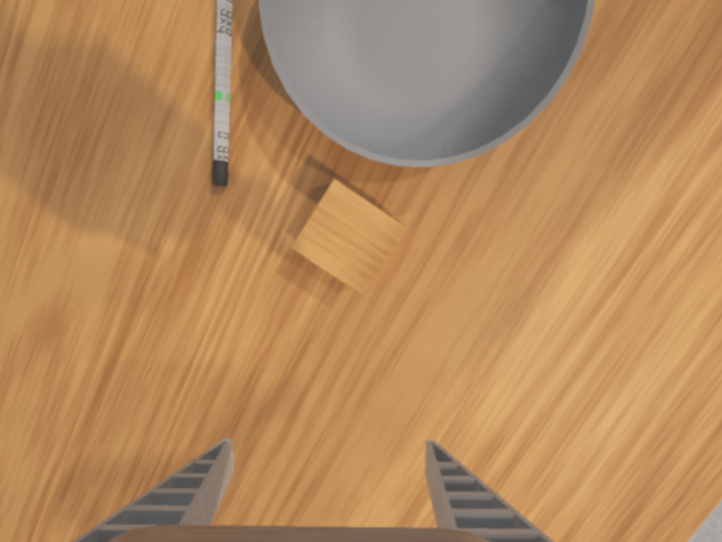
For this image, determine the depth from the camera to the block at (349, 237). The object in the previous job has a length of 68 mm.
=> Measured from the camera, the block at (349, 237) is 184 mm away.
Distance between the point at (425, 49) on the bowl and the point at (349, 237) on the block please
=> As the crow flies, the point at (425, 49) on the bowl to the point at (349, 237) on the block is 105 mm.
